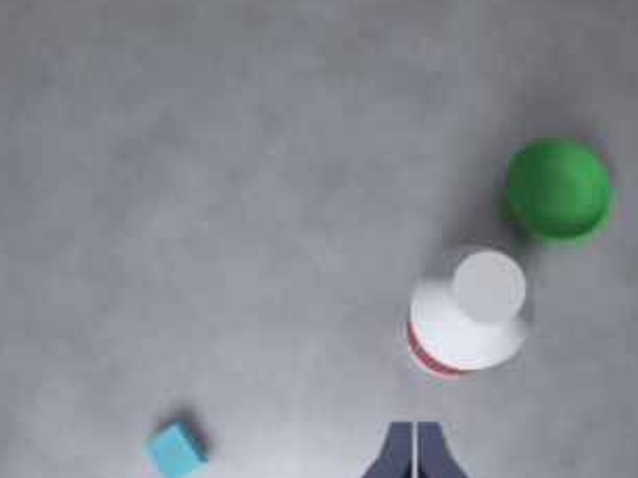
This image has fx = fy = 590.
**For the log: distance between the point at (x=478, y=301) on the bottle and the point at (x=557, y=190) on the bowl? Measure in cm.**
Looks like 19.5 cm.

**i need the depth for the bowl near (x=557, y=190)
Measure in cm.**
Approximately 38.3 cm.

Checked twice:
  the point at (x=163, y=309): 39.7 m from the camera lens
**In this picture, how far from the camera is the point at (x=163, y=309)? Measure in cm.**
About 39.7 cm, going by the photo. Is 39.7 m a typo?

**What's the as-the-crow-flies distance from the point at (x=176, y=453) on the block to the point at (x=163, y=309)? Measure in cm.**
Straight line: 9.8 cm.

